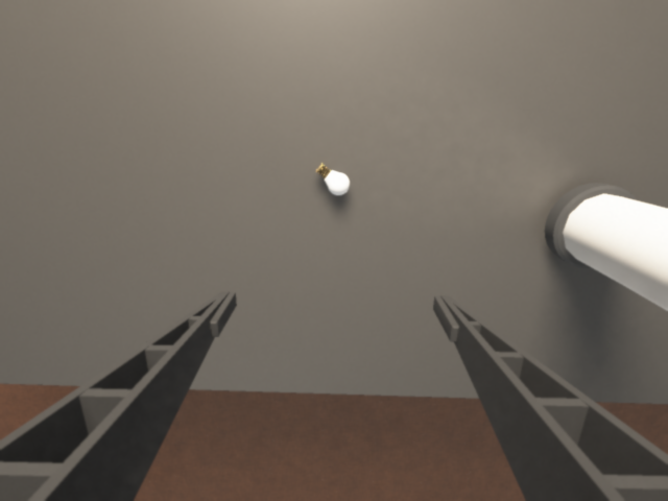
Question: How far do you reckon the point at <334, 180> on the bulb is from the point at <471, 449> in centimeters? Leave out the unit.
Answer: 154.1

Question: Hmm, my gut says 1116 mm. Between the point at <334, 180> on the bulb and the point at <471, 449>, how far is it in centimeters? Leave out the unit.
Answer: 154.1

